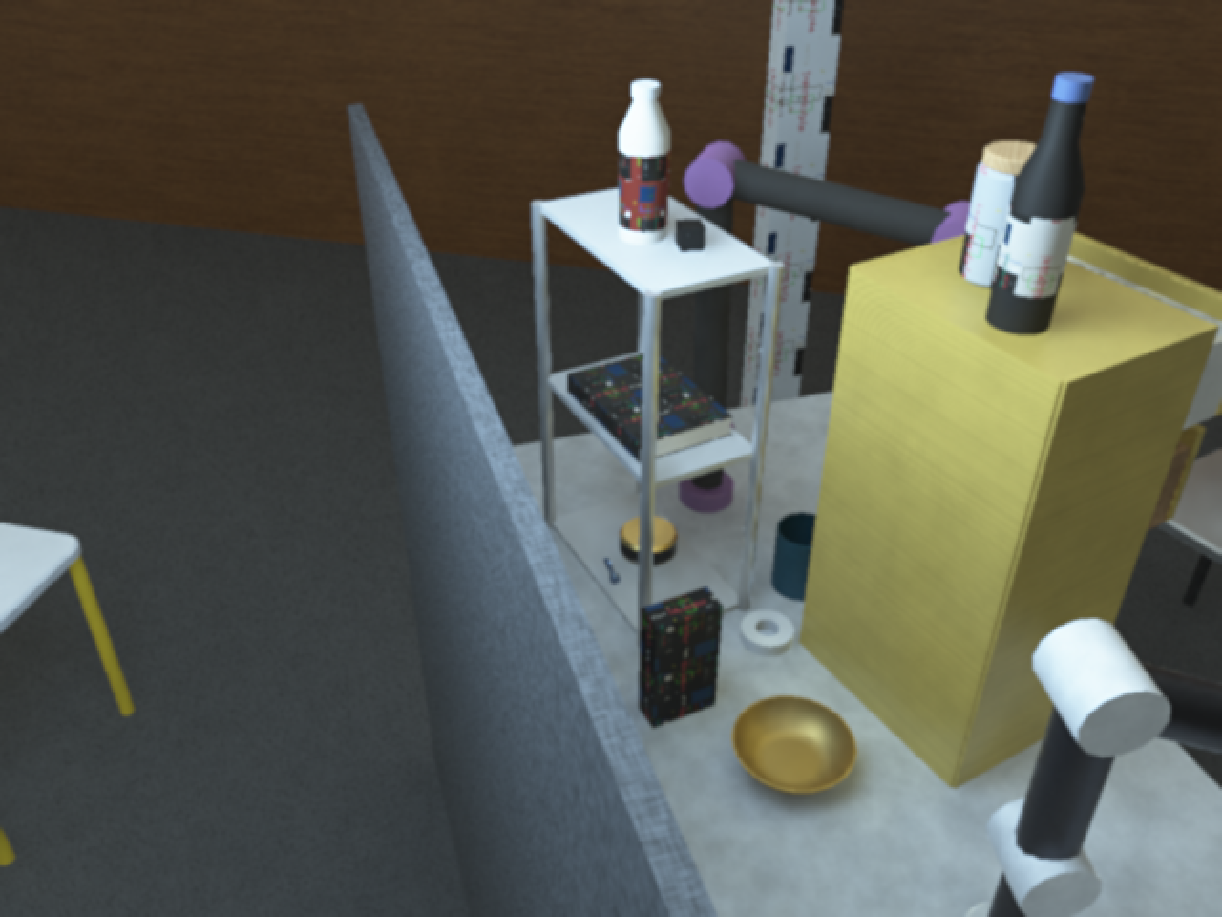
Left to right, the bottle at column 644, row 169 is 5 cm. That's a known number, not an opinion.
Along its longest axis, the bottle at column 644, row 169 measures 16 cm.
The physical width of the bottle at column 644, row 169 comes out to 5 cm.
